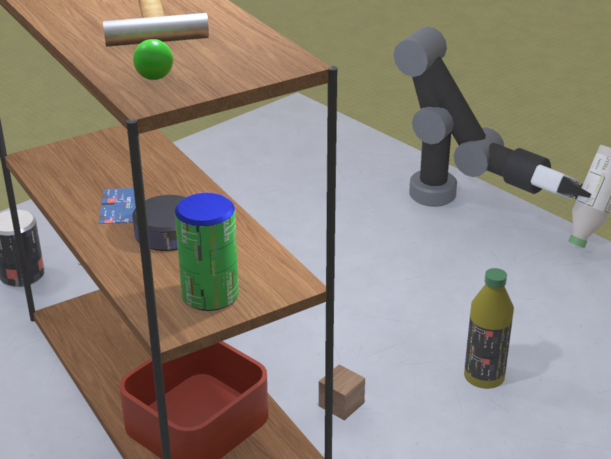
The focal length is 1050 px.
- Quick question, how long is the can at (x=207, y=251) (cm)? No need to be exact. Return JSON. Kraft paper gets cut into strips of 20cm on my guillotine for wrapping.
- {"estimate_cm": 13}
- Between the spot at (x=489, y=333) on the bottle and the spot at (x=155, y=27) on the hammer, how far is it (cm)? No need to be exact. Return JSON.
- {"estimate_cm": 65}
